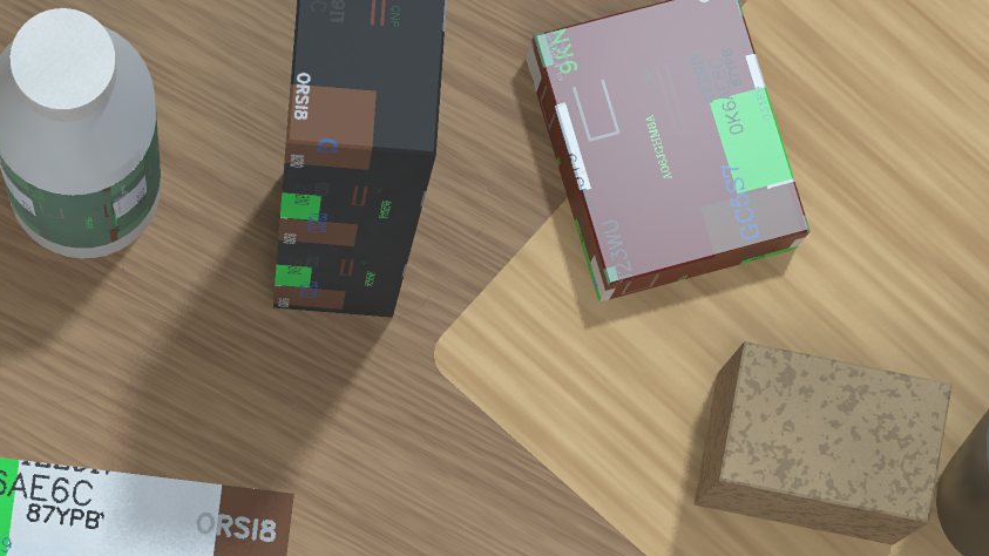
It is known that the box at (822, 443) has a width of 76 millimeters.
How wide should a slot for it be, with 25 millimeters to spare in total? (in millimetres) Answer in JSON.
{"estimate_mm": 101}

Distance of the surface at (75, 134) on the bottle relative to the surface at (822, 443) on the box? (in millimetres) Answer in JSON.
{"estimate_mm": 254}

